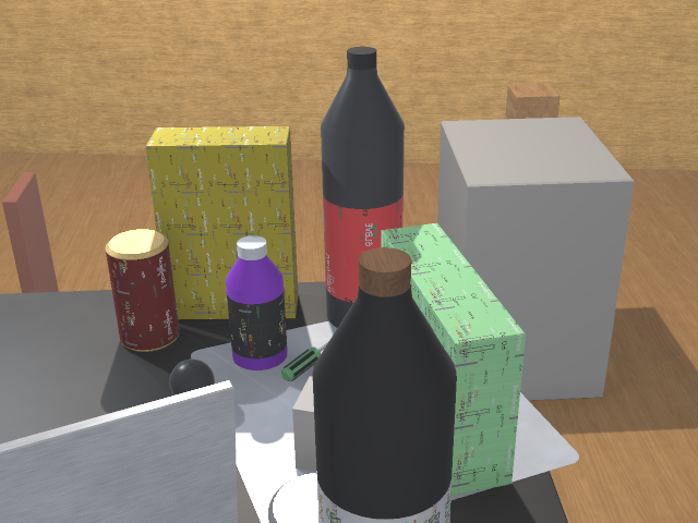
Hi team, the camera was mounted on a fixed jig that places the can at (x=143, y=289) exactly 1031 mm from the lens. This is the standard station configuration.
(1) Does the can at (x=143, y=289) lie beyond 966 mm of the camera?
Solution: Yep.
